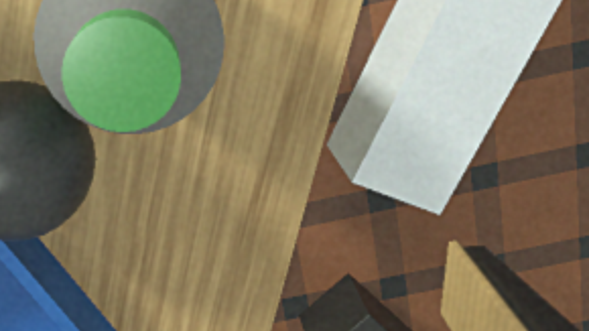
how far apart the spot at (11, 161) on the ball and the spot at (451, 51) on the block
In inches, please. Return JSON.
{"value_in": 7}

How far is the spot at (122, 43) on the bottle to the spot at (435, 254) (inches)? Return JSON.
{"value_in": 9}

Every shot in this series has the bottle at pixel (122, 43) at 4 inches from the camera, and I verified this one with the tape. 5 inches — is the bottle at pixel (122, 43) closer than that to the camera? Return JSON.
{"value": true}

